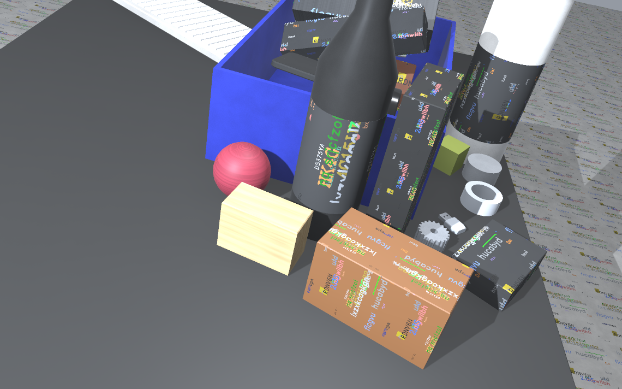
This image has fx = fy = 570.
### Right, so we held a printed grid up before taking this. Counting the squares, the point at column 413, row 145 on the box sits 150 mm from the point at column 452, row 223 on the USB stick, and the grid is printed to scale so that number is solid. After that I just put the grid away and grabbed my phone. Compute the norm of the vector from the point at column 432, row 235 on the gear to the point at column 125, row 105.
349 mm

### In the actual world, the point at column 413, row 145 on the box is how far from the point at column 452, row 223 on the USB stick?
150 mm

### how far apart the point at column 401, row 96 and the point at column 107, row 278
415 mm

